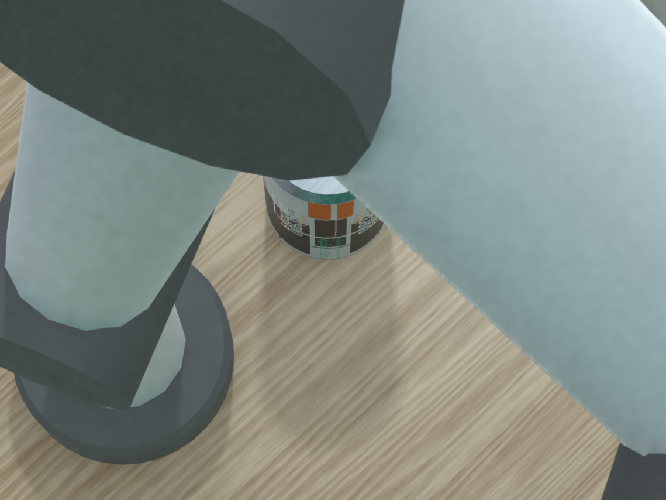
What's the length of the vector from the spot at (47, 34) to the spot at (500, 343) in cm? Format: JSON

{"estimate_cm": 63.6}

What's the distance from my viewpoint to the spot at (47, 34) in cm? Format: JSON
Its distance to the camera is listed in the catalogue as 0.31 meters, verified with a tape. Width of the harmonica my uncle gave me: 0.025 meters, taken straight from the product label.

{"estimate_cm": 31}

